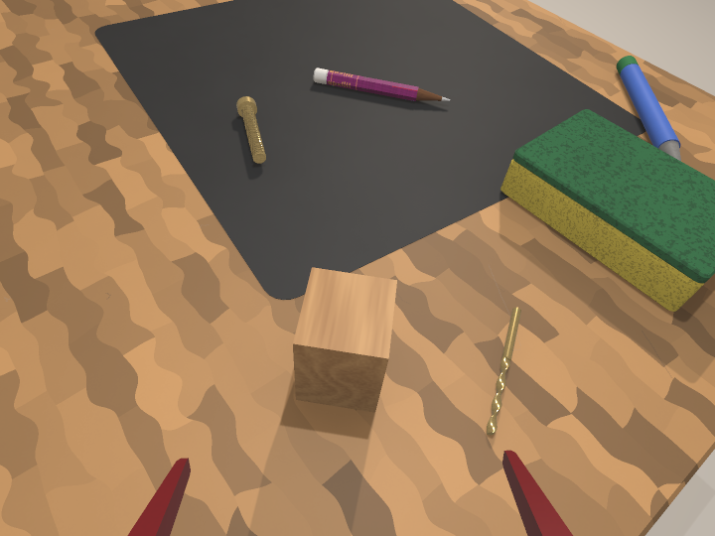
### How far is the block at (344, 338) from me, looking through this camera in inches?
About 6.9 inches

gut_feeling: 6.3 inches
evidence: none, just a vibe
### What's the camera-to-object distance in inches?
About 6.9 inches

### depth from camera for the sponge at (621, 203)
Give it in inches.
About 10 inches

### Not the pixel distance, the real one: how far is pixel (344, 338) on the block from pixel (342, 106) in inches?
About 8.4 inches

